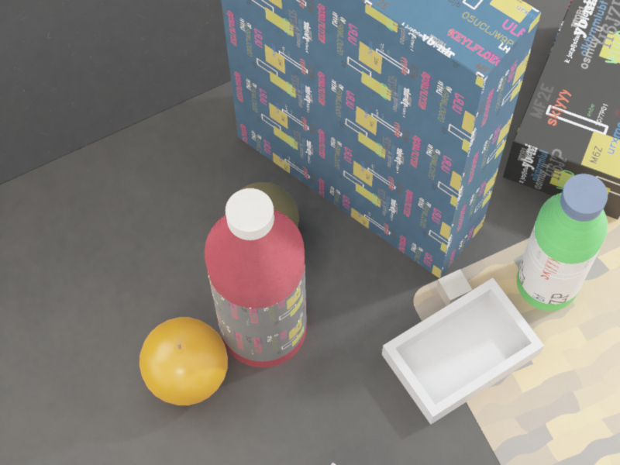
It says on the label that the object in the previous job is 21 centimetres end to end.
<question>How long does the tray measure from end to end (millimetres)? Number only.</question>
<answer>105</answer>
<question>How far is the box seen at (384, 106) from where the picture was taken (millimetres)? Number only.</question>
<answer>847</answer>
